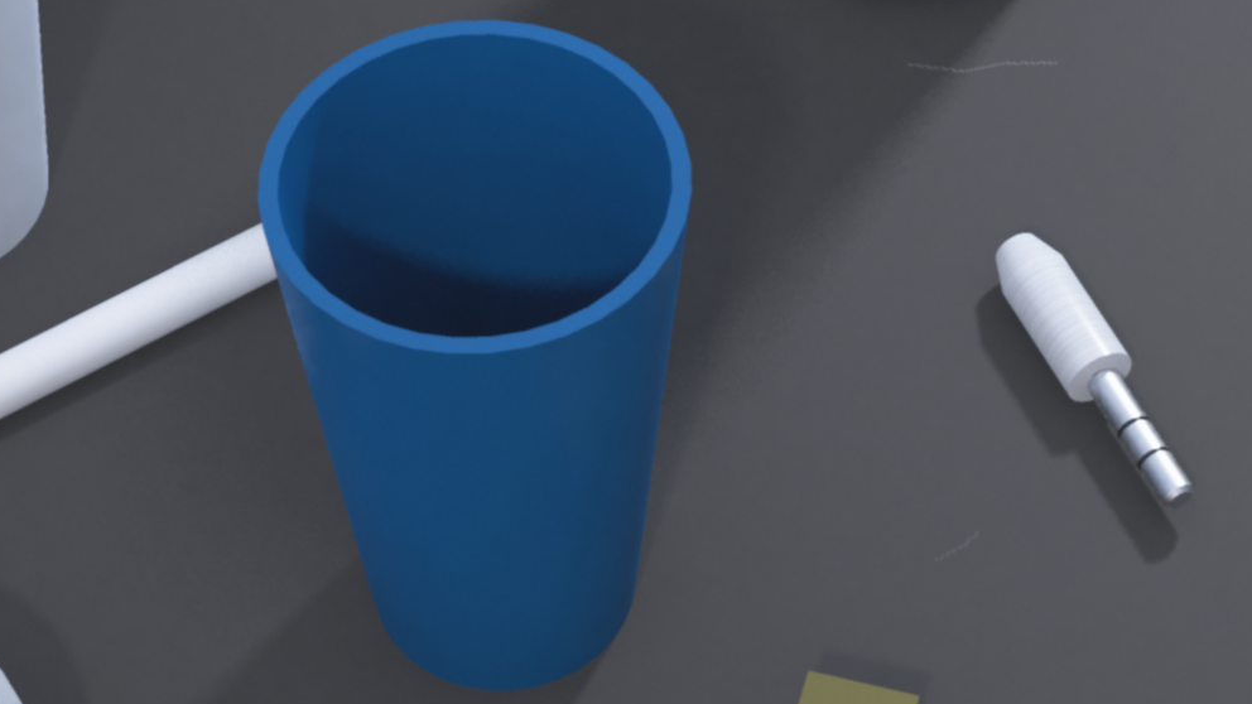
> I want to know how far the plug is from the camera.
The range from the camera to the plug is 0.669 m.
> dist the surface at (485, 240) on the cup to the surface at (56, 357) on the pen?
A string stretched from the surface at (485, 240) on the cup to the surface at (56, 357) on the pen would measure 0.099 m.
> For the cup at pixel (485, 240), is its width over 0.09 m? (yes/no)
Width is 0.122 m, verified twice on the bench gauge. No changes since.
yes
